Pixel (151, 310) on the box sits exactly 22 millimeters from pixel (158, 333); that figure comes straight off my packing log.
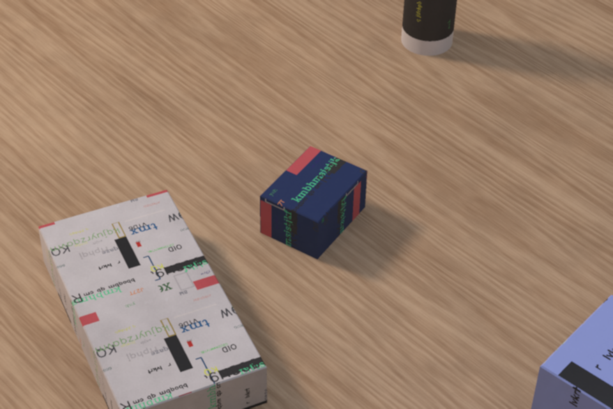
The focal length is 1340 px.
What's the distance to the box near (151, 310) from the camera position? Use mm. That's 903 mm.
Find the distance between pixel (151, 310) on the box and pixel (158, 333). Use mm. I get 22 mm.
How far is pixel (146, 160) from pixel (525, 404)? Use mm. I get 366 mm.
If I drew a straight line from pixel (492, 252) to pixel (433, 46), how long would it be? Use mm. Straight line: 245 mm.
